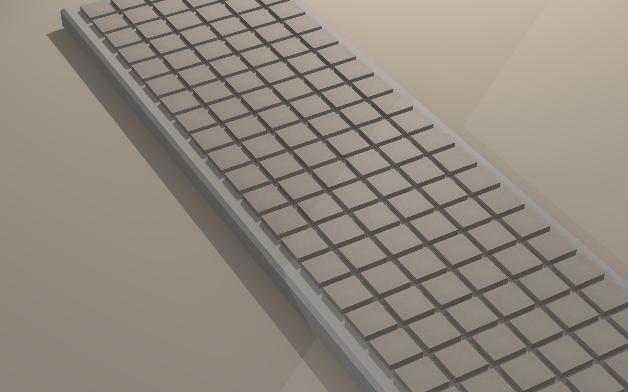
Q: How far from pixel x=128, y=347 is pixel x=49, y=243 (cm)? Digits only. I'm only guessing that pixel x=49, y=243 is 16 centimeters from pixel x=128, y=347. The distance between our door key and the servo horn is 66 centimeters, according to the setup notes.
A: 8.3
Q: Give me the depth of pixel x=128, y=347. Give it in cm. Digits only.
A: 53.5
